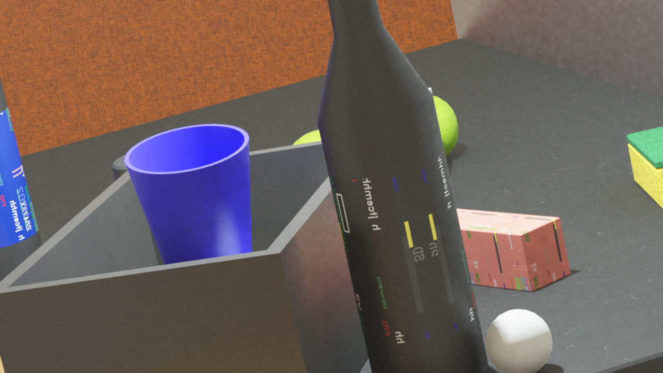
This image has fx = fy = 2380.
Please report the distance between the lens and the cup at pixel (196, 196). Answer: 160 centimeters
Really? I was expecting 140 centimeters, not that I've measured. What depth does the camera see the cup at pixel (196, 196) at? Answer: 160 centimeters
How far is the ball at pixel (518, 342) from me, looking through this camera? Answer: 150 centimeters
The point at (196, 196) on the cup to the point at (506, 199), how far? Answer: 44 centimeters
